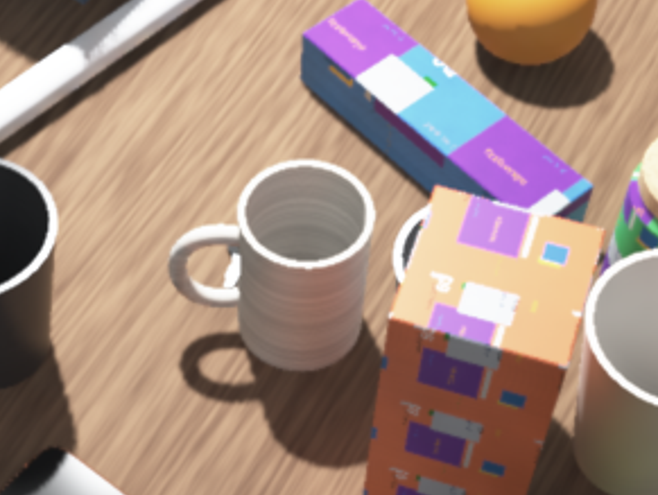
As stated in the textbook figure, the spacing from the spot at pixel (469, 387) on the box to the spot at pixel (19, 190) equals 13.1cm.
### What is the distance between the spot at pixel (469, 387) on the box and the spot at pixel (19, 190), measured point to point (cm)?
13.1cm

